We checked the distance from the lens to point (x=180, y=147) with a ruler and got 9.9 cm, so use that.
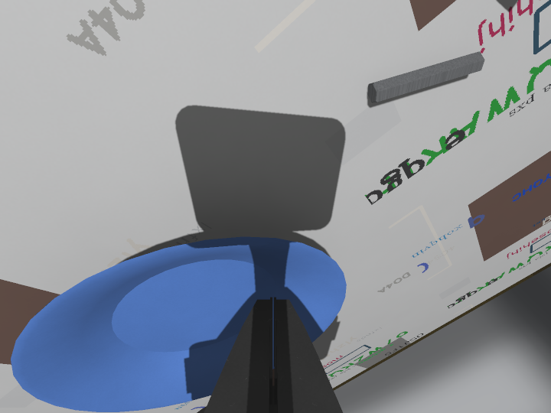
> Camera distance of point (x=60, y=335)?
11.9 cm
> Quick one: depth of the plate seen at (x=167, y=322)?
15.5 cm
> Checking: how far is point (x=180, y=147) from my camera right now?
9.9 cm
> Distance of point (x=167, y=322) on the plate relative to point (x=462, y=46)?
16.7 cm
